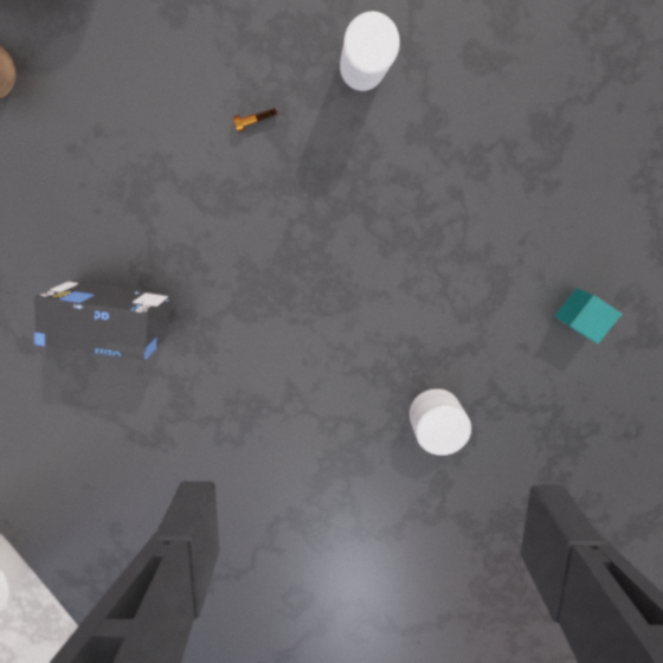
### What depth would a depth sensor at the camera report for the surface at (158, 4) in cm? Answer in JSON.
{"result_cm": 33.2}

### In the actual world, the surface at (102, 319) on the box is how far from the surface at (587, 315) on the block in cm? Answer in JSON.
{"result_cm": 34.9}

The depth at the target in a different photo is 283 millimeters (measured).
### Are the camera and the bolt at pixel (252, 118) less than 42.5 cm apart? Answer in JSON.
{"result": true}

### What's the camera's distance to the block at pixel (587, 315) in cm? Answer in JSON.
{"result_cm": 37.4}

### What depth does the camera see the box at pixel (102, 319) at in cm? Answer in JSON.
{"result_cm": 33.8}

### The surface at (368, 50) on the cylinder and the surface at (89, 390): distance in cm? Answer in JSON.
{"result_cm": 33}

